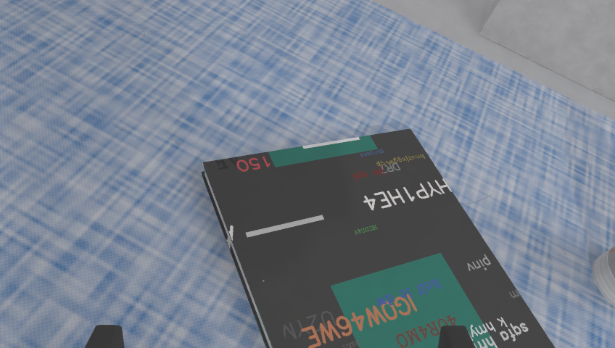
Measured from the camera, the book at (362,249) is 29.8 cm away.
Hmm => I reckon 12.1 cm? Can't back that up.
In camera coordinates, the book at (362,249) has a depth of 29.8 cm.
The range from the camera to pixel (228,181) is 30.3 cm.
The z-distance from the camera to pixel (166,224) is 28.7 cm.
